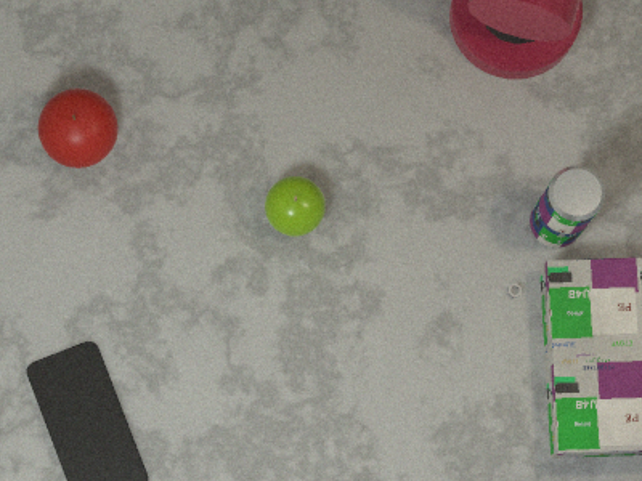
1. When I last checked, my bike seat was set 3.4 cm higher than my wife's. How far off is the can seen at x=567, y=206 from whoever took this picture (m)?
1.81 m
